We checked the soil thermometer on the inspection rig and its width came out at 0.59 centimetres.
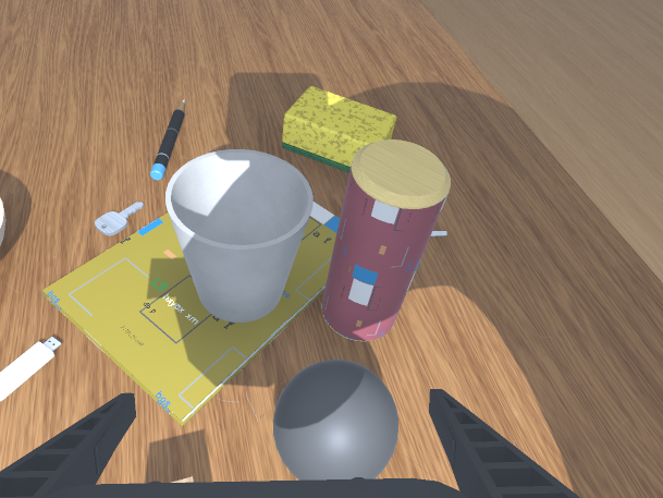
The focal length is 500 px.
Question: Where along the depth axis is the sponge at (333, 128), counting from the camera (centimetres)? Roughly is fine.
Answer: 44 centimetres.

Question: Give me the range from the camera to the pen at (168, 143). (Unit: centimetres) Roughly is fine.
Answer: I'd say 44 centimetres.

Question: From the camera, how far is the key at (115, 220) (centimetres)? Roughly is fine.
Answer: About 38 centimetres.

